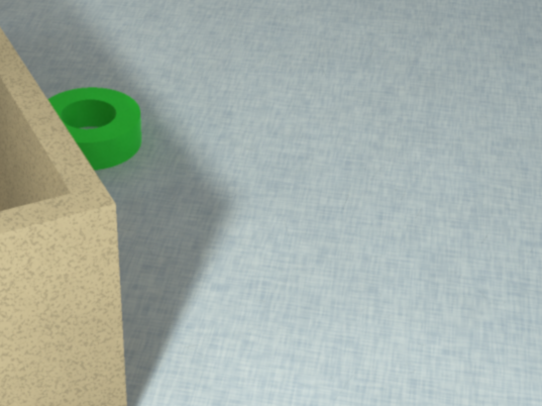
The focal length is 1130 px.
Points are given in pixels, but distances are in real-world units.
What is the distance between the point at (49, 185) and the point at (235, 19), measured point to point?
Somewhere around 36.8 cm.
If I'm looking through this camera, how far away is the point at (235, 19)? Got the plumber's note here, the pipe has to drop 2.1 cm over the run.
Close to 78.9 cm.
